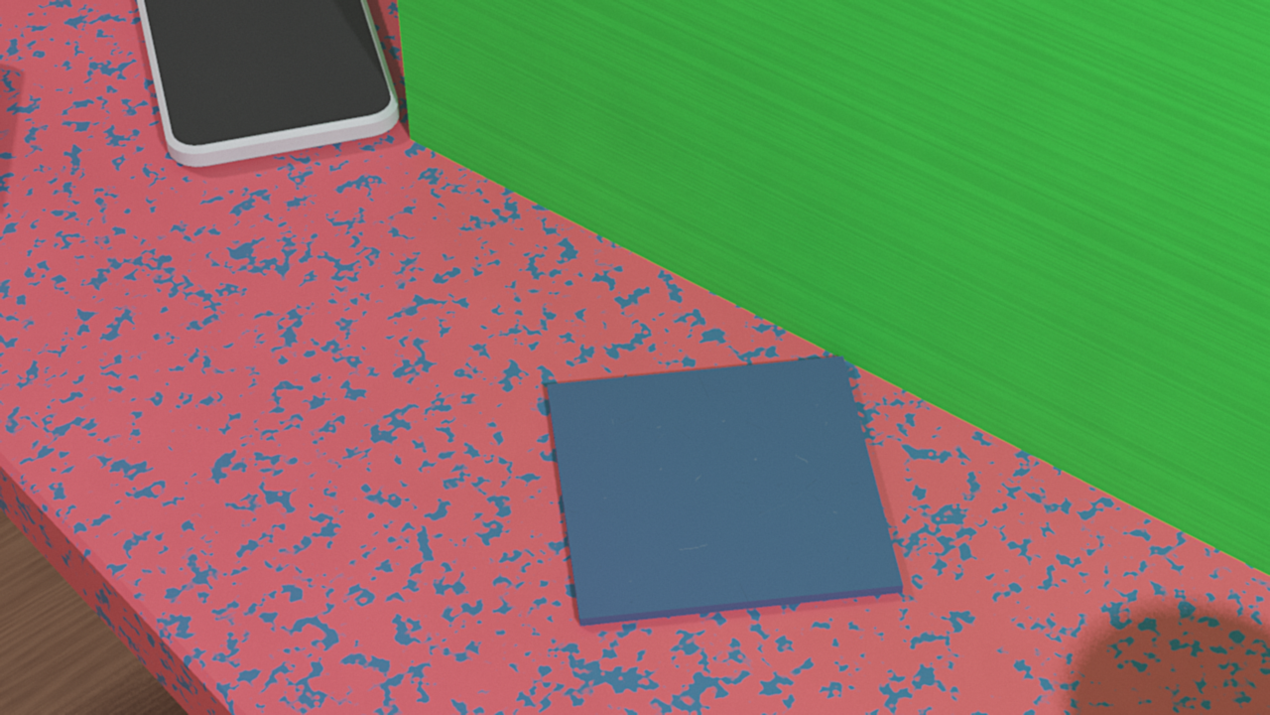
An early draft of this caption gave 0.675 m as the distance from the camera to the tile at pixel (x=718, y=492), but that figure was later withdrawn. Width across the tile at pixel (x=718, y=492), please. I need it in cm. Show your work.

Depth: about 64.0 cm
Endpoints: (564, 505), (873, 473)
Size in the image = sqrt((873 - 564)^2 + (505 - 473)^2) = 311 px
Focal length: about 2420 px
Actual size = depth * size in the image / focal length = 64.0 * 311 / 2420 = 8.2 cm
